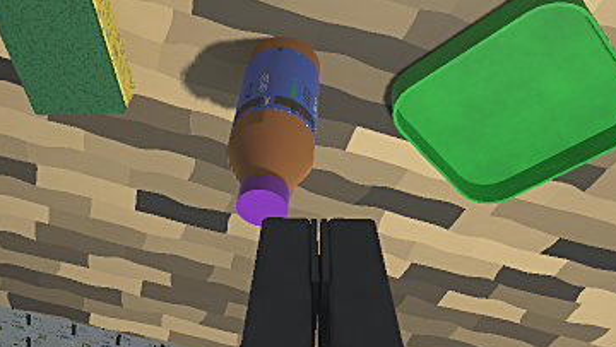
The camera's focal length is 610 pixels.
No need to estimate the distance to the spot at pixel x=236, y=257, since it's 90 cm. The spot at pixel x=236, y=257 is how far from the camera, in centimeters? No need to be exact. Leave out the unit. 90
